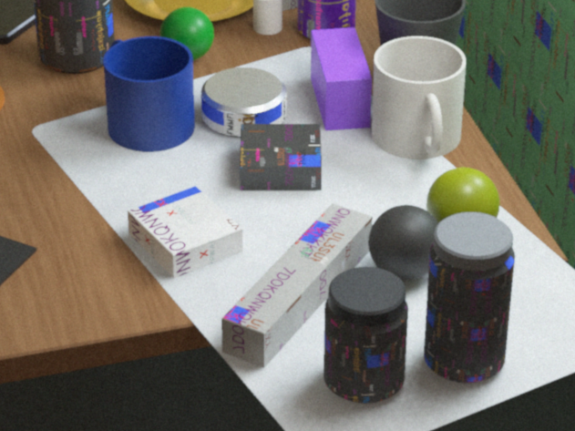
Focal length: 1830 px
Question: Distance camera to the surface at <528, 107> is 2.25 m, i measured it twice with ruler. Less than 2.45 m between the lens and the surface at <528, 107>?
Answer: yes

